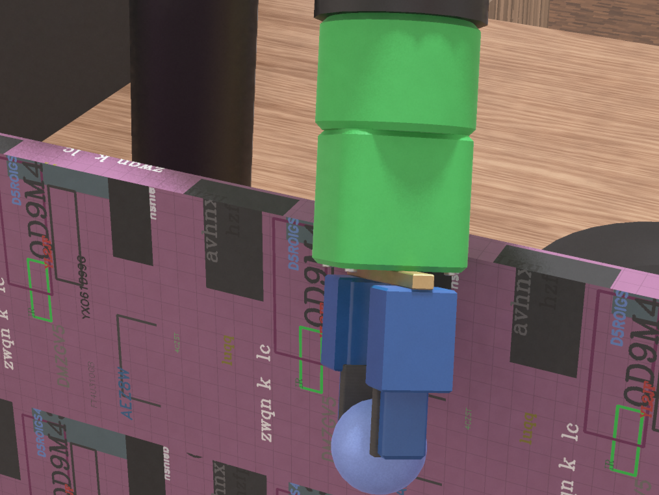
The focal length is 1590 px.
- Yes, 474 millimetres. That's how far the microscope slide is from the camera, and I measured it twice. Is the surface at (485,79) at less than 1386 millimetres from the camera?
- no
